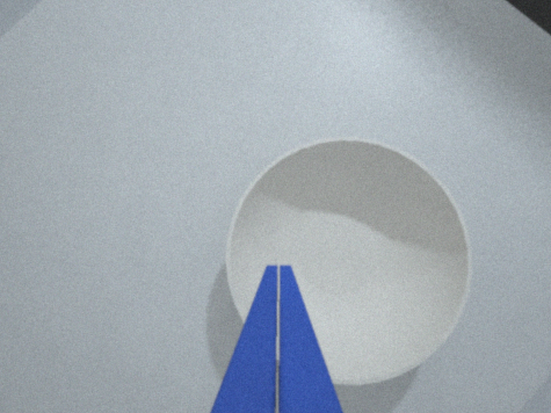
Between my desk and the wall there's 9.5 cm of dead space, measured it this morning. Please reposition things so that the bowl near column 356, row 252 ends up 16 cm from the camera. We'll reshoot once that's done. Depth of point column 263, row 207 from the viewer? 25.9 cm
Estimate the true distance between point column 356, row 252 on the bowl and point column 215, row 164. 15.4 cm
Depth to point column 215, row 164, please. 29.5 cm
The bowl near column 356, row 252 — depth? 27.6 cm
